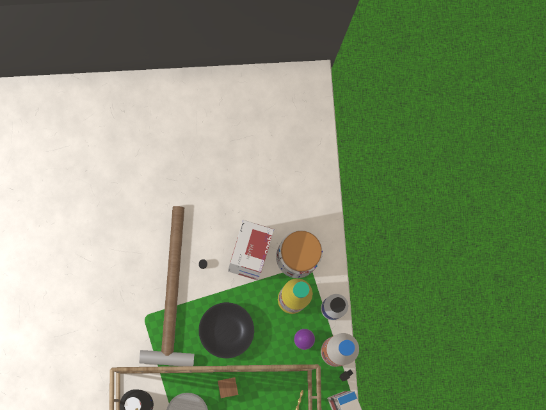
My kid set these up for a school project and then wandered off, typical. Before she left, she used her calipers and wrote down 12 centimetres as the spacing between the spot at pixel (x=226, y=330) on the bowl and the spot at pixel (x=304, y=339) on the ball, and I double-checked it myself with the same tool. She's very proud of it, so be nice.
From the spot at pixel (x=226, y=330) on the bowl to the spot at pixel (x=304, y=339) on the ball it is 12 centimetres.
